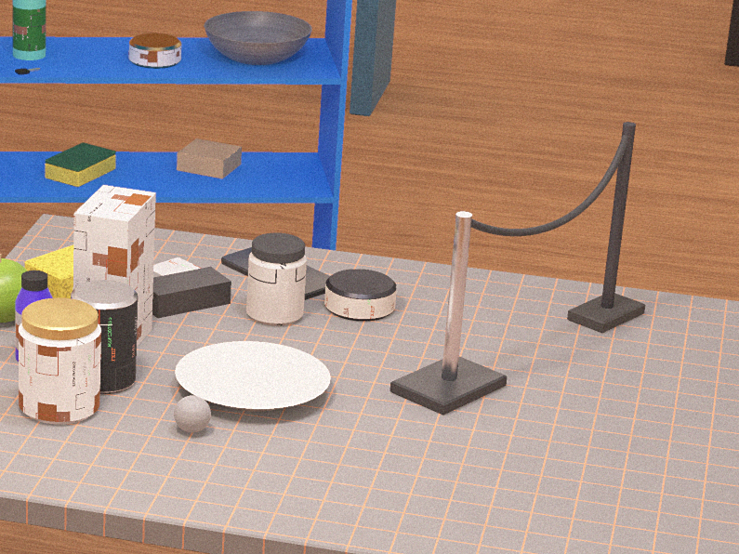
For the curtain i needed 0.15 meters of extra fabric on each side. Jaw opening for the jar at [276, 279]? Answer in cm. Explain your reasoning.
Depth: about 270.6 cm
Edge pixels: (248, 277), (305, 281)
Size in the image = sqrt((305 - 248)^2 + (281 - 277)^2) = 57 px
Focal length: about 2300 px
Physical size = depth * size in the image / focal length = 270.6 * 57 / 2300 = 6.7 cm
